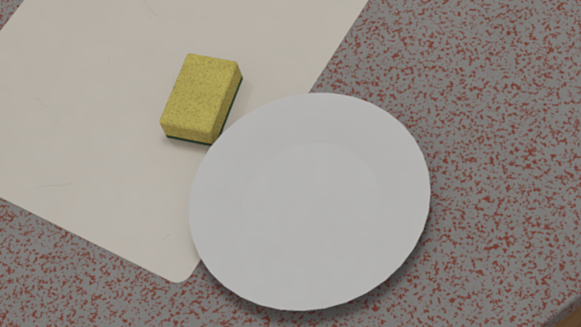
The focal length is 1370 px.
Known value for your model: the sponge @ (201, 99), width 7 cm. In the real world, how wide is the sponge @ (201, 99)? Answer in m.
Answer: 0.07 m.
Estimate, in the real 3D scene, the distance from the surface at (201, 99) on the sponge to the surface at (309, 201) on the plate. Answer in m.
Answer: About 0.18 m.
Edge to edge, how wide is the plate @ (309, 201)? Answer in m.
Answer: About 0.26 m.
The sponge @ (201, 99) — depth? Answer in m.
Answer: About 1.56 m.
